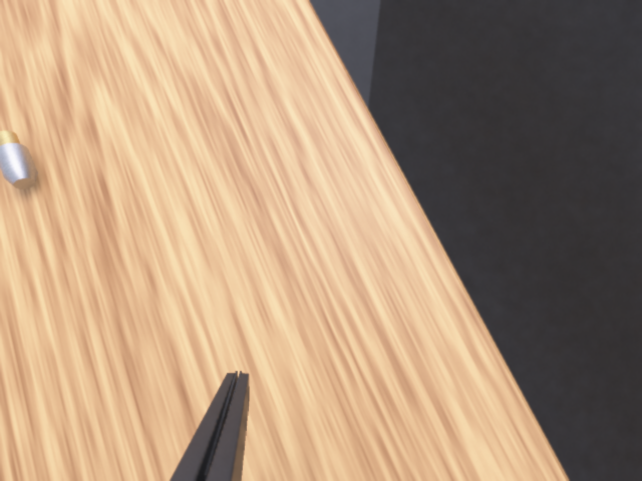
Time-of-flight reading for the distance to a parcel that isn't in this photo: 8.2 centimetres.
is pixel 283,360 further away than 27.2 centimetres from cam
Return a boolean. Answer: False
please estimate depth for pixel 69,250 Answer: 22.8 centimetres.
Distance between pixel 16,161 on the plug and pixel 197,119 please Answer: 10.5 centimetres.
